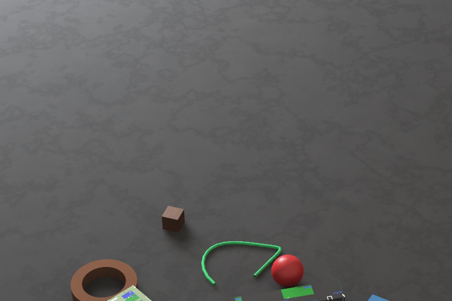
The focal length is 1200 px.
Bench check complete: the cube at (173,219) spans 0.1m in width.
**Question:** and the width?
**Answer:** 0.1m

